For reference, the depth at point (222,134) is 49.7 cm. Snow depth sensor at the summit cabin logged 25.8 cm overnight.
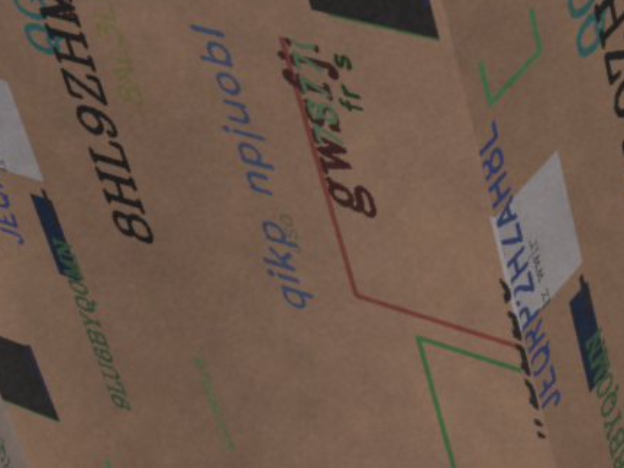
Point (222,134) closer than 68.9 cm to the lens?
Yep
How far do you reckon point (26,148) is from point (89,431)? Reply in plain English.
I get 8.9 cm.
